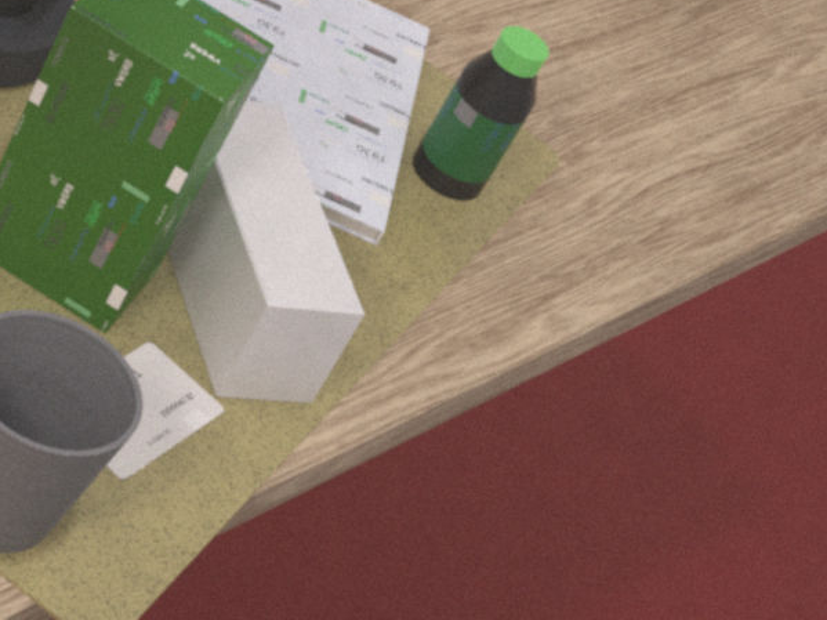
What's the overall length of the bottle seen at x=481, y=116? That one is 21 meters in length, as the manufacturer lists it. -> 21 meters can't be right. It looks like about 0.1 meters.
